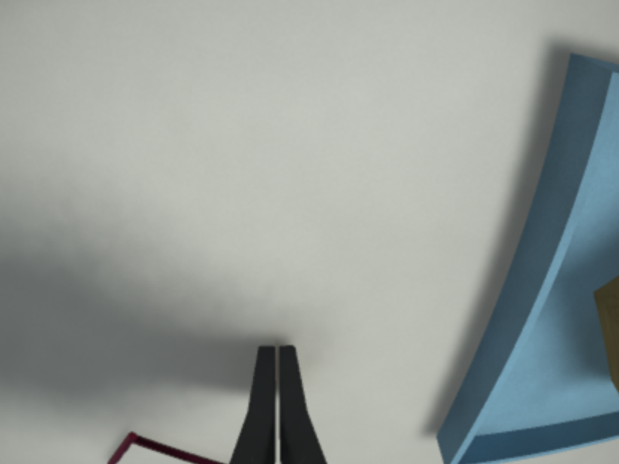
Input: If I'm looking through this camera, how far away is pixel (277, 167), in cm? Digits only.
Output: 8.8
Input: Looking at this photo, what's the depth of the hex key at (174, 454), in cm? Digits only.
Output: 13.4
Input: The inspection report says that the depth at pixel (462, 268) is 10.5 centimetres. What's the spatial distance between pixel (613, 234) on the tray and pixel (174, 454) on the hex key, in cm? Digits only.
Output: 14.1
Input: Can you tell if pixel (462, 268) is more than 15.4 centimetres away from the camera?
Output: no
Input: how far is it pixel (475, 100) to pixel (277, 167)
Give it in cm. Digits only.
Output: 4
